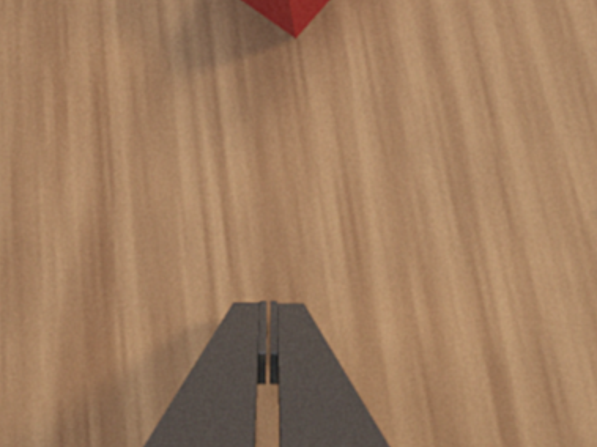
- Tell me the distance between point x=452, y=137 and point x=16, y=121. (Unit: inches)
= 5
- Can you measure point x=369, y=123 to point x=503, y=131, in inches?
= 1.4
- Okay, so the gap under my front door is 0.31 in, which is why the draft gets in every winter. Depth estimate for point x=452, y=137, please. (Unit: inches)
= 6.8
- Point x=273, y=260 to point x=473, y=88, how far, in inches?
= 2.9
